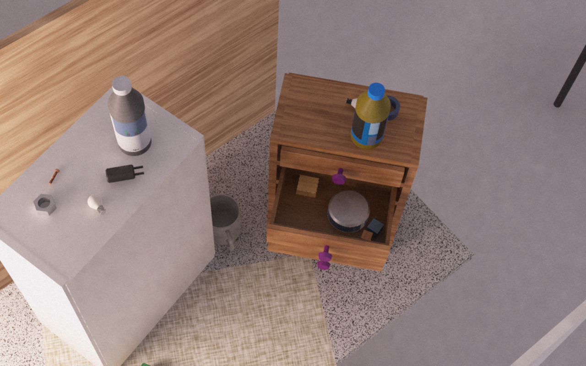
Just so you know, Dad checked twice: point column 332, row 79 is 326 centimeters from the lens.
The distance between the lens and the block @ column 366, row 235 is 177 centimeters.
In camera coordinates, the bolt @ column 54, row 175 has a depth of 152 centimeters.
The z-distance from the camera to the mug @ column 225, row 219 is 208 centimeters.
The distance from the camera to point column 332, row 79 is 326 centimeters.
